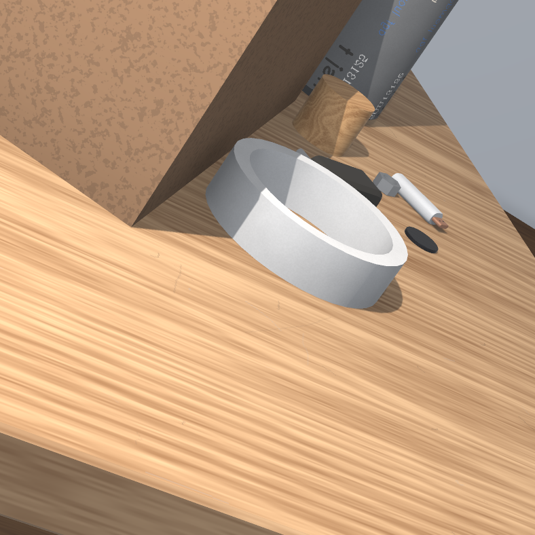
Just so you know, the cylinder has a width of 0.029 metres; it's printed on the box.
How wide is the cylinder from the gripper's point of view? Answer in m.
0.029
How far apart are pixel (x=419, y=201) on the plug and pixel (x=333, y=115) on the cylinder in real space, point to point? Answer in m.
0.058
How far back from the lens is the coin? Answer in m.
0.673
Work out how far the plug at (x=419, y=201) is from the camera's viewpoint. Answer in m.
0.708
